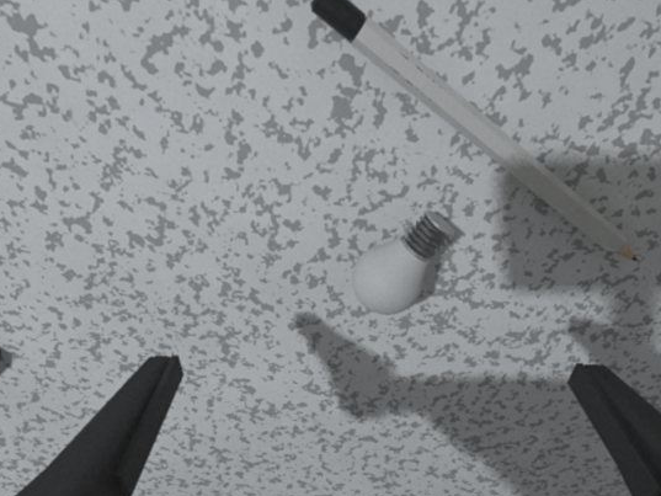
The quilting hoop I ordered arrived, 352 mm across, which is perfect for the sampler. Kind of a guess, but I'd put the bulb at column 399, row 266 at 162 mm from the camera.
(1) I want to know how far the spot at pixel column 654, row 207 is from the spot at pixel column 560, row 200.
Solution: 37 mm.
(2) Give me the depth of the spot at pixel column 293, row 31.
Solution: 110 mm.
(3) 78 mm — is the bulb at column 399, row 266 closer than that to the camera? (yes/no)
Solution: No.
